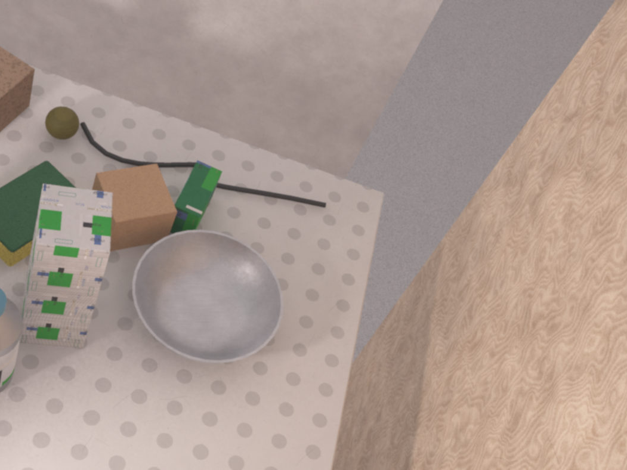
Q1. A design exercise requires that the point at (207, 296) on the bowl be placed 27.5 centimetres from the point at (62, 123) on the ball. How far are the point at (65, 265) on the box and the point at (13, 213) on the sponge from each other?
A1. Looks like 19.4 centimetres.

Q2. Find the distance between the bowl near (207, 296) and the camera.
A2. The bowl near (207, 296) sits about 121.2 centimetres away.

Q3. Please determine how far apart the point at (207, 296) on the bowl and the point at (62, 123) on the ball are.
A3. Straight line: 27 centimetres.

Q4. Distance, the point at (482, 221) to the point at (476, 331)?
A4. Looks like 17.6 centimetres.

